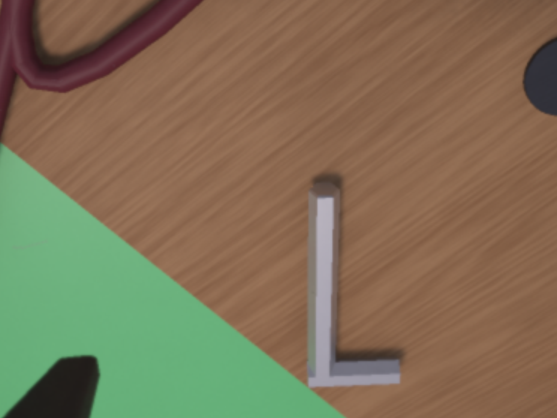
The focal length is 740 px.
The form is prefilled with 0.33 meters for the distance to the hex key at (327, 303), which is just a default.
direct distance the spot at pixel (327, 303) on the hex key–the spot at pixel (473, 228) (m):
0.05
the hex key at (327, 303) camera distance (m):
0.21
